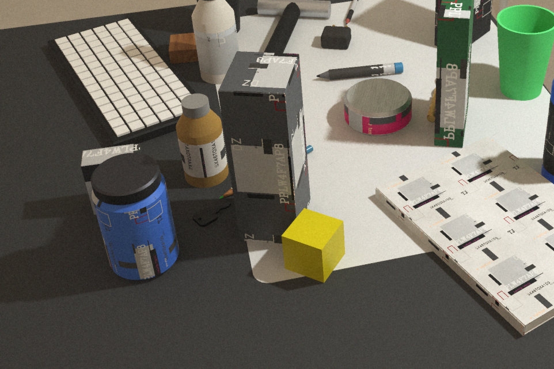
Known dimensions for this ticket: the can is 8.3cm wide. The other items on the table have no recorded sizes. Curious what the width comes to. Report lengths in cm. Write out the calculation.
Physical span ≈ 8.3 cm (given)
Answer: 8.3 cm
